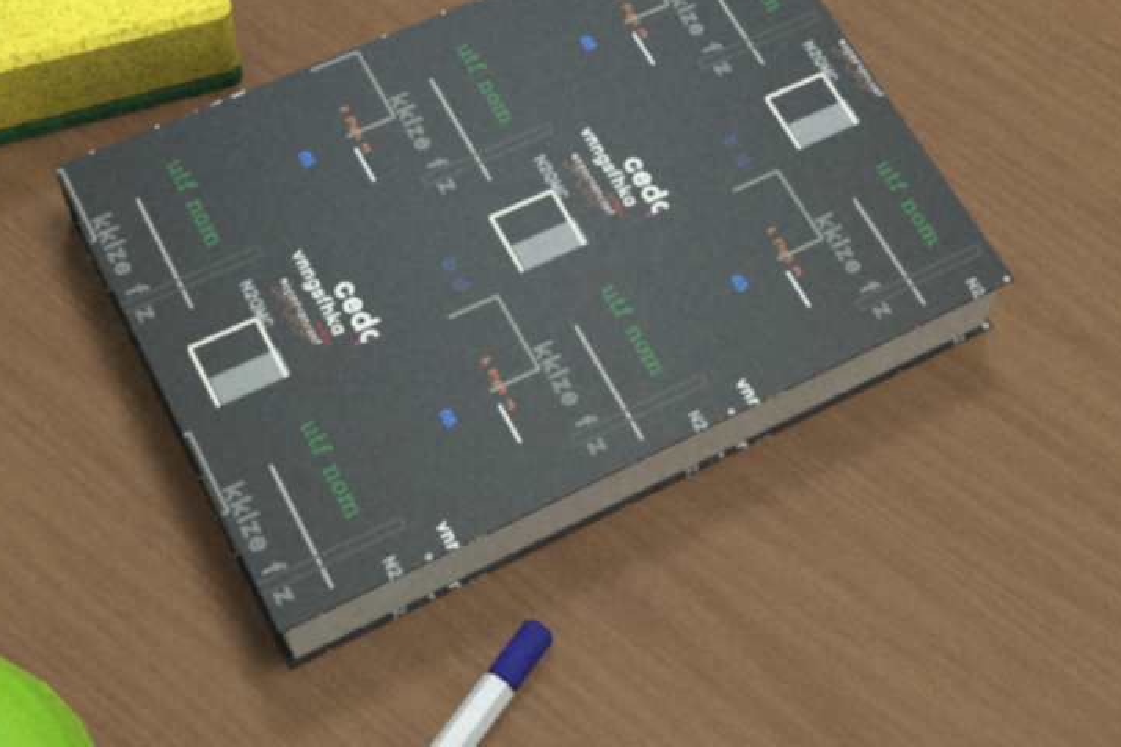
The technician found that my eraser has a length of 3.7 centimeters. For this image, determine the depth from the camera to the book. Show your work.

Physical size ≈ 17.7 cm
Edge pixels: (169, 420), (872, 77)
Size in the image = √((872 - 169)² + (420 - 77)²) = 782 px
Focal length ≈ 2140 px
Depth = focal length × physical size / size in the image = 2140 × 17.7 / 782 = 48.4 cm
